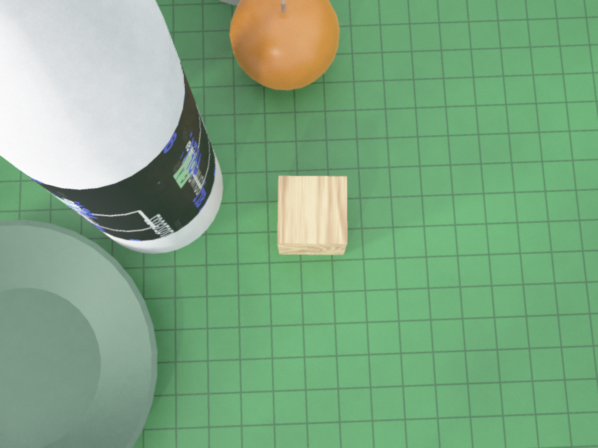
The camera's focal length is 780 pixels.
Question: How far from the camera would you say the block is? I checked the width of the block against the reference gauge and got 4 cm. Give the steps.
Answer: Actual size ≈ 4.0 cm (given)
Edge pixels: (278, 215), (346, 215)
Size in the image = 346 - 278 = 68 px
Distance from the camera = focal length × actual size / size in the image = 780 × 4.0 / 68 = 45.9 cm
